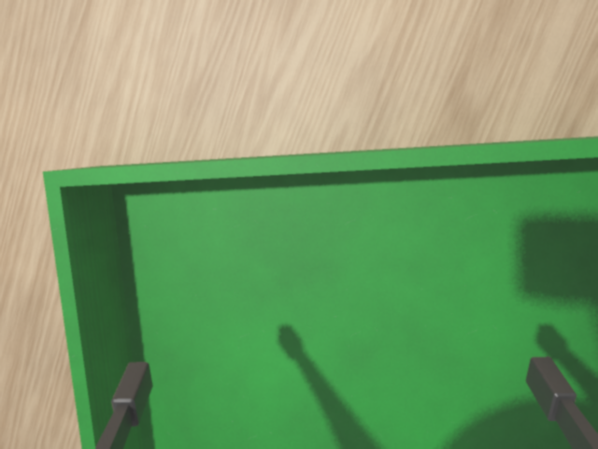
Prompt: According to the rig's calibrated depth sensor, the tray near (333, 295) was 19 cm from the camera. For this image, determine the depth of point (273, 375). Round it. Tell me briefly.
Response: 20 cm from the camera.

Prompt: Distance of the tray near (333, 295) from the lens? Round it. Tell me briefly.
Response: 19 cm from the camera.

